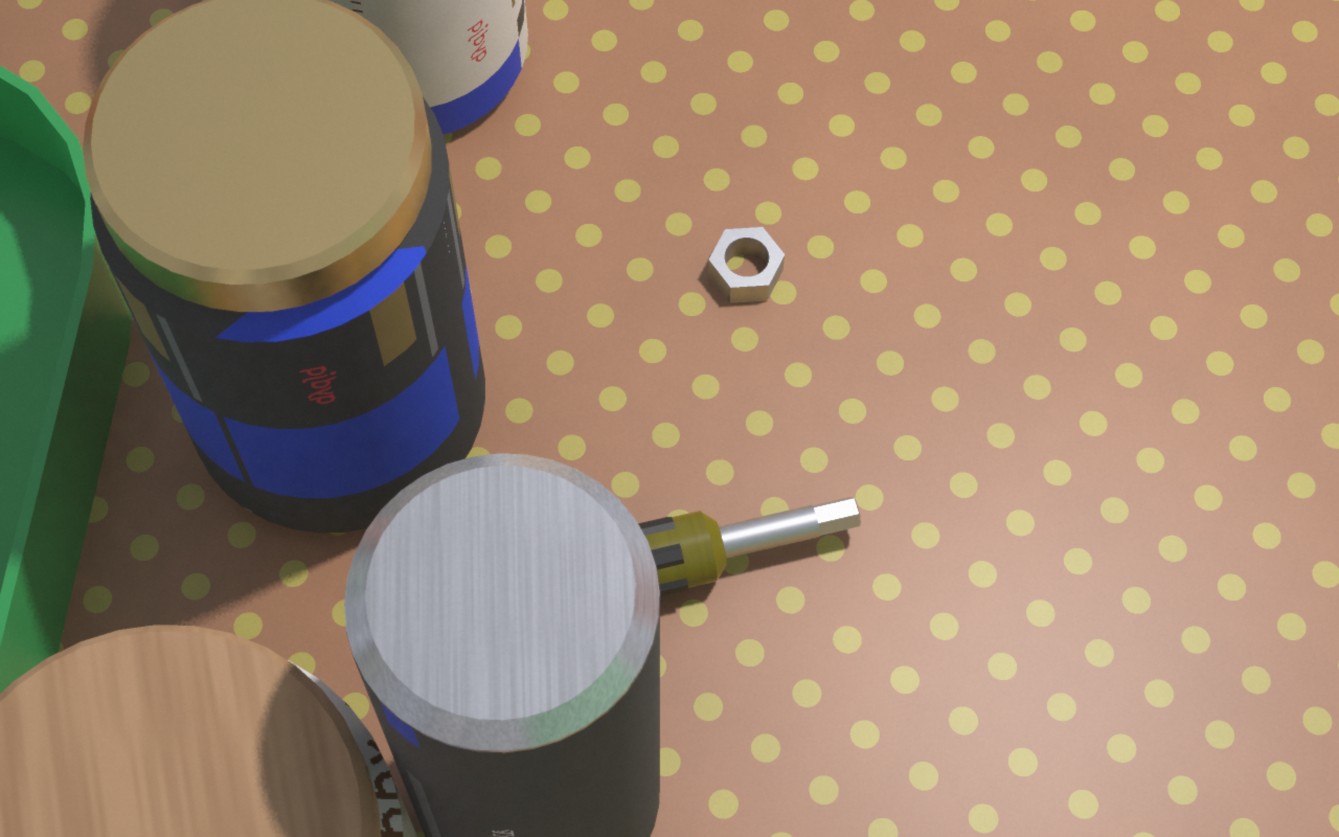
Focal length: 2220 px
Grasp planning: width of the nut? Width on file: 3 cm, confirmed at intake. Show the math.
Physical span = 3.0 cm (from the question)
Answer: 3.0 cm
